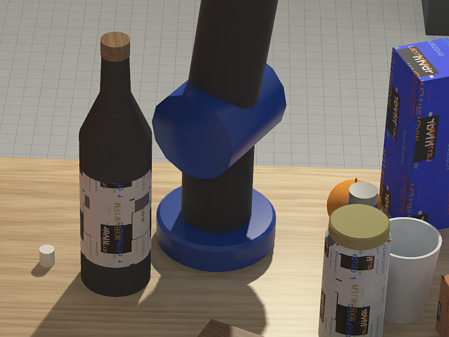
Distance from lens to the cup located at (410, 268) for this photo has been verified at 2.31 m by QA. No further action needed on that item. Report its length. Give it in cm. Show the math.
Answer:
Distance ≈ 231.0 cm (as stated)
Opposite edges: (410, 322), (415, 219)
Size in the image = √((415 - 410)² + (322 - 219)²) = 103 px
Focal length ≈ 2040 px
Actual size = distance × size in the image / focal length = 231.0 × 103 / 2040 = 11.7 cm
